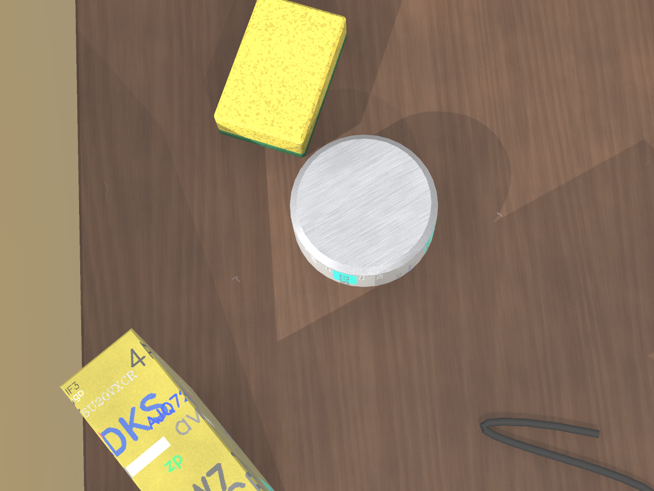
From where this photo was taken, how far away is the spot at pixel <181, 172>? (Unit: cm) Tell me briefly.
The depth is 70.7 cm.

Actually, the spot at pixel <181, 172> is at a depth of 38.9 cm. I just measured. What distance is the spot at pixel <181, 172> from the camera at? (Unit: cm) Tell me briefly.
It's 38.9 cm away.

